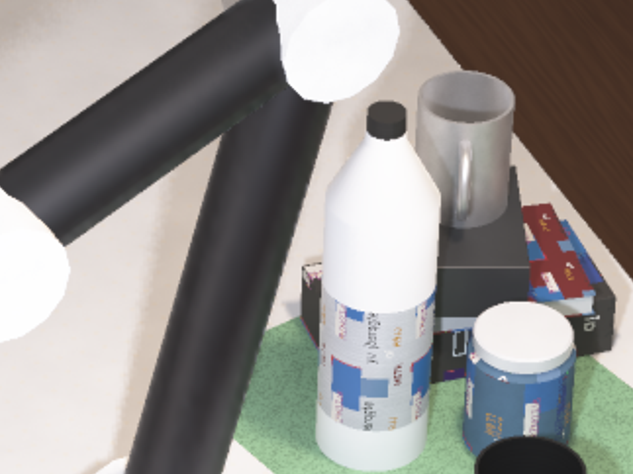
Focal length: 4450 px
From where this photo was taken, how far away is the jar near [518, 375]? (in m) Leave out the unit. 3.43
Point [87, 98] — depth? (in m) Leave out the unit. 3.88
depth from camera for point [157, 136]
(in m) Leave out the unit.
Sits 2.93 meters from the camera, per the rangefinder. 2.93
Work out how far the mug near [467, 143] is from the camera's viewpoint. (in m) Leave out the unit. 3.47
